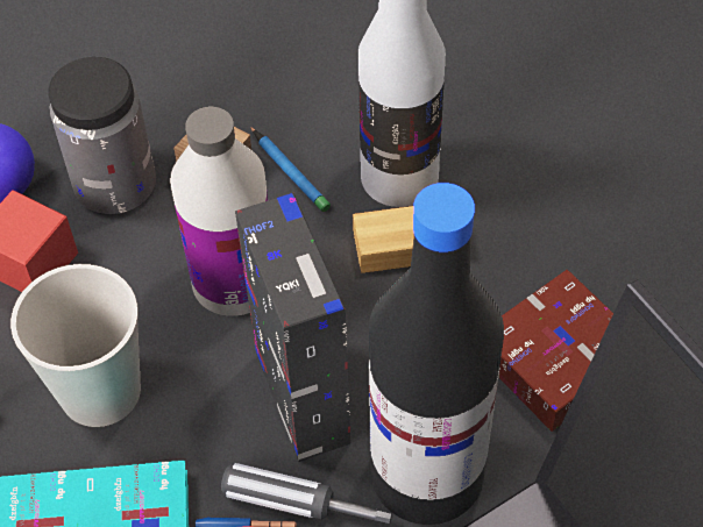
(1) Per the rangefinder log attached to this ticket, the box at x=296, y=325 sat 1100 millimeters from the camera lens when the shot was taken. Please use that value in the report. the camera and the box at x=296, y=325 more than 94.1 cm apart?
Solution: yes
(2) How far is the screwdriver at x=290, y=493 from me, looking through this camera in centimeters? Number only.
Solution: 124.3
